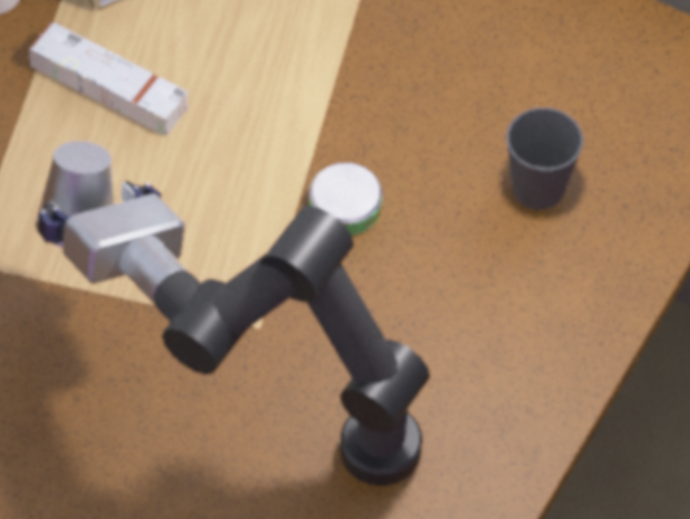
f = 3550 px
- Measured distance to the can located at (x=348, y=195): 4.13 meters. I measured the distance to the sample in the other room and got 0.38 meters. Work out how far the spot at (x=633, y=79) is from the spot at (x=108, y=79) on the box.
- 0.63 meters
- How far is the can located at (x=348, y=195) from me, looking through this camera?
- 4.13 meters
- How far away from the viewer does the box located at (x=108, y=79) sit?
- 4.21 meters
